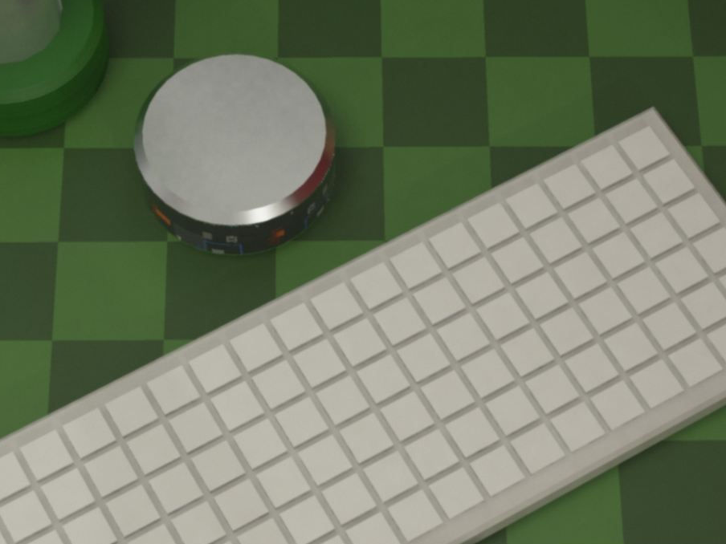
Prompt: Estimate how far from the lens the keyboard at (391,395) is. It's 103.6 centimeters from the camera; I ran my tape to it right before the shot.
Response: 103.6 centimeters

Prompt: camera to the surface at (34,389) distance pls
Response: 105.8 centimeters

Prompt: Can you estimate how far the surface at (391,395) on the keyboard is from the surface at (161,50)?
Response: 24.6 centimeters

